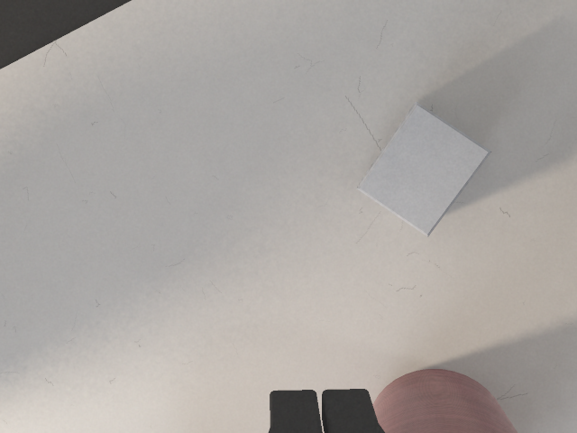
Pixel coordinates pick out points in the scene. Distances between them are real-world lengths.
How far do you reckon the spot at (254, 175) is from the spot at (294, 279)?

43 millimetres

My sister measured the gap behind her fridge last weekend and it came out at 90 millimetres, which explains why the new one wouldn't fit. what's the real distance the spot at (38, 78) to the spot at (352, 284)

146 millimetres

